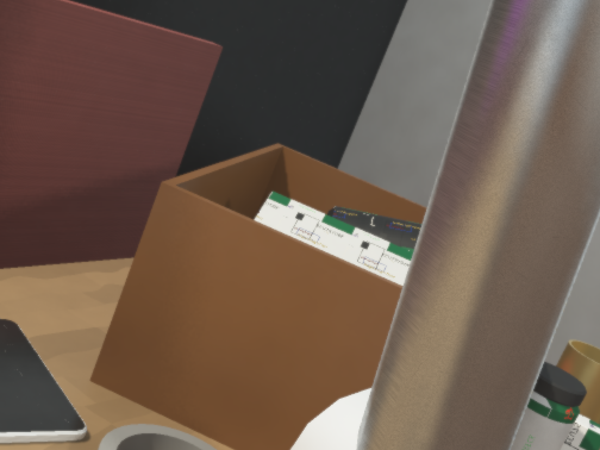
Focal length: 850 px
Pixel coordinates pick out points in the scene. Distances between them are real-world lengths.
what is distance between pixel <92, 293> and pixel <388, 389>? 0.509 meters
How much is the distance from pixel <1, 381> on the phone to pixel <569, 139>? 0.44 meters
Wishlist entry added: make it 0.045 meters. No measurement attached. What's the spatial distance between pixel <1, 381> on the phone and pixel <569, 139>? 0.44 meters
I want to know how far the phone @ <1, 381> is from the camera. 0.598 meters
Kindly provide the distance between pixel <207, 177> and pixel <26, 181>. 0.395 meters
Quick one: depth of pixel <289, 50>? 4.344 meters
